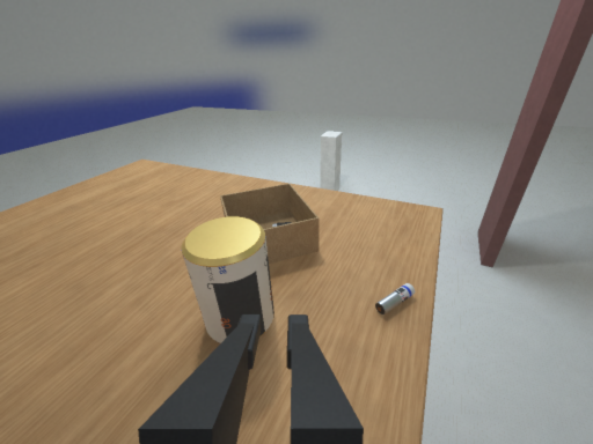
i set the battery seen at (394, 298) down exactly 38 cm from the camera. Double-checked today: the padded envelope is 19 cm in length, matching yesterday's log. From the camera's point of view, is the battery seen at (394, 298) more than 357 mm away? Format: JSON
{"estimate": true}
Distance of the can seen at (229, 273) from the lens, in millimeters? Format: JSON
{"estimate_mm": 284}
